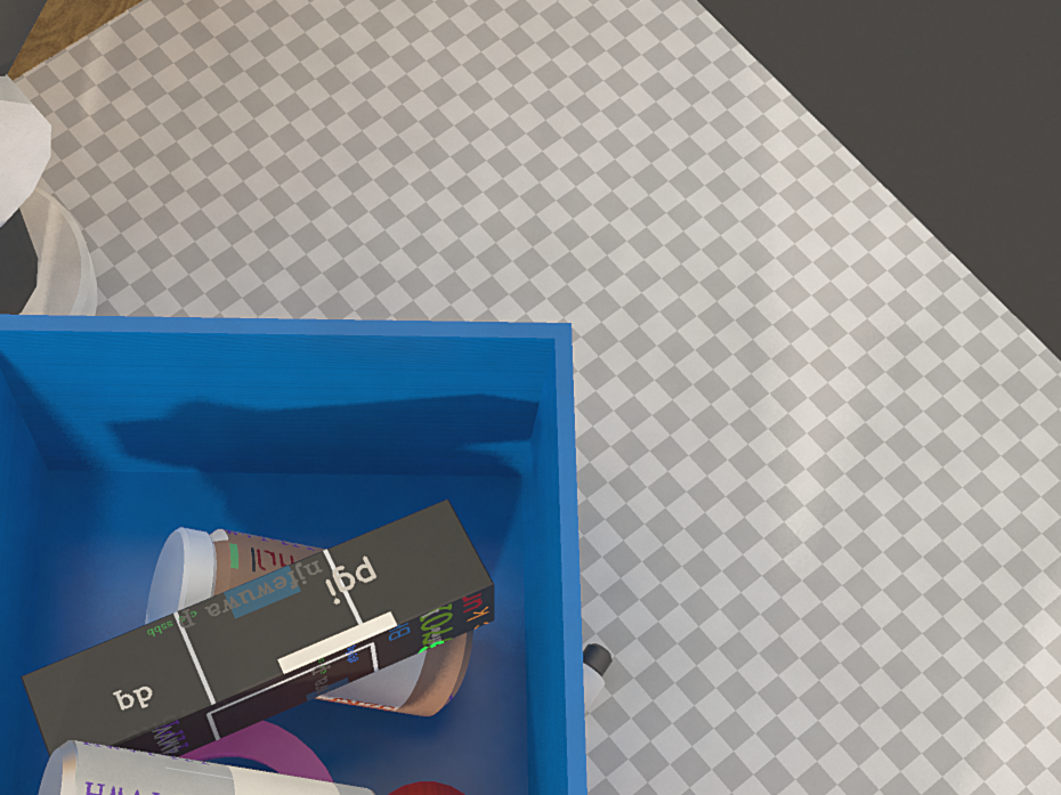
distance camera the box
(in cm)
approximately 71.8 cm

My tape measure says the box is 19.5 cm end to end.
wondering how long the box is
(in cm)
19.5 cm

